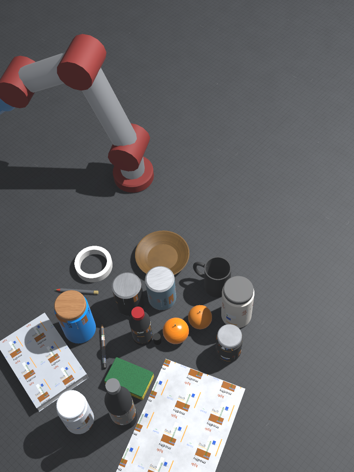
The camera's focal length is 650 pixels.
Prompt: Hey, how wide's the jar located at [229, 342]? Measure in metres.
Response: 0.06 m

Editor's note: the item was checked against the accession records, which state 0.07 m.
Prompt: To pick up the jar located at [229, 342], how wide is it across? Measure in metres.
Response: 0.07 m

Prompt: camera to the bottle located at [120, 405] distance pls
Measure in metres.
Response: 1.57 m

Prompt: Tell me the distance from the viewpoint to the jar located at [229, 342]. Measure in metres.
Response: 1.72 m

